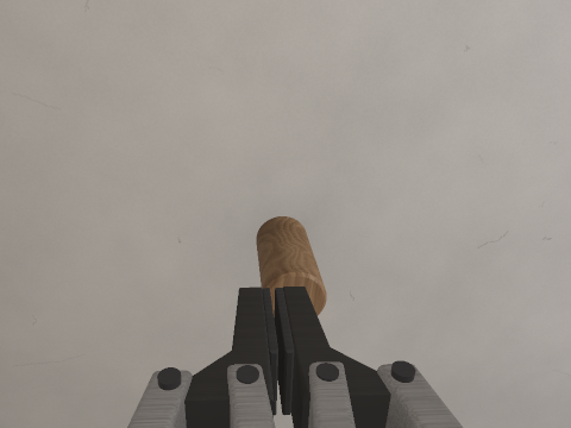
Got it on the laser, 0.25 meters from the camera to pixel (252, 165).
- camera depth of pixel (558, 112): 0.26 meters
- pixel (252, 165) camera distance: 0.25 meters
